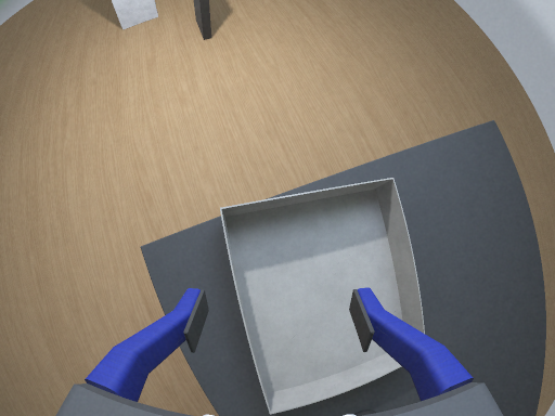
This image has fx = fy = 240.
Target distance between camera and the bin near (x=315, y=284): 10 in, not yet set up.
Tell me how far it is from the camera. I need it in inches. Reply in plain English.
It's 15 in away.
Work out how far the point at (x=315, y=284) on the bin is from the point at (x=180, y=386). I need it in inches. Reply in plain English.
Around 40 in.
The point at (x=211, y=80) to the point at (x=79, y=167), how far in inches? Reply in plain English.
It comes to 35 in.
